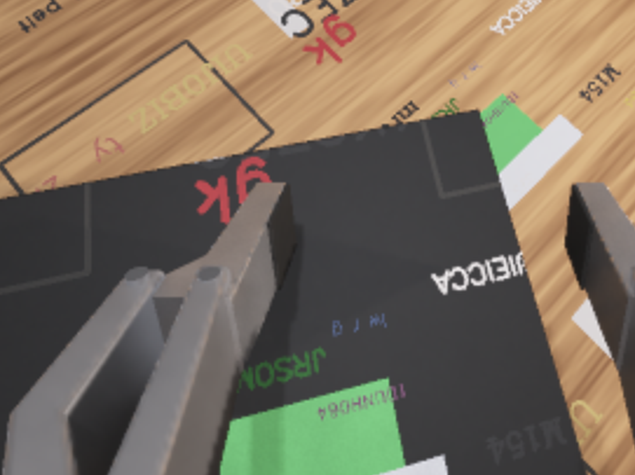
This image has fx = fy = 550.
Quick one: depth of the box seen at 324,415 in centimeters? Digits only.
17.1

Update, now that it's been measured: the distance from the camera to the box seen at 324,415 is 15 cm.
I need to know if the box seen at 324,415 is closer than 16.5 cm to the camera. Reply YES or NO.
YES.

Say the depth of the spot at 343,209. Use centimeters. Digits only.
15.9

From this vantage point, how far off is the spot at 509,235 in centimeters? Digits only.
15.2

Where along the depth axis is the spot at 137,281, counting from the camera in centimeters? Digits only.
11.1

